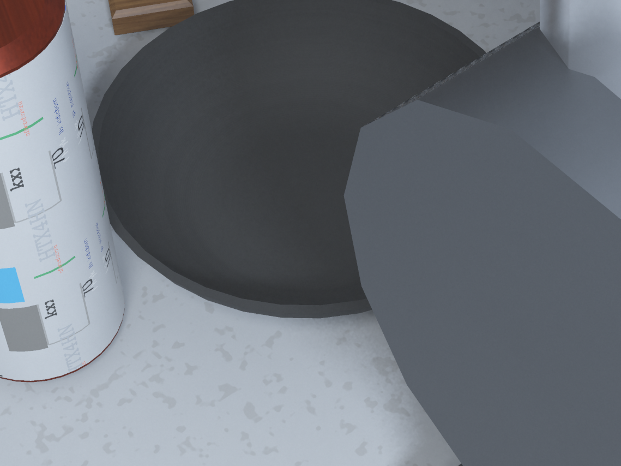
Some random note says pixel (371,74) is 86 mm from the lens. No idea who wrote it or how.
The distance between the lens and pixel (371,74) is 521 mm.
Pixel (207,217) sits 494 mm from the camera.
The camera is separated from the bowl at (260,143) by 515 mm.
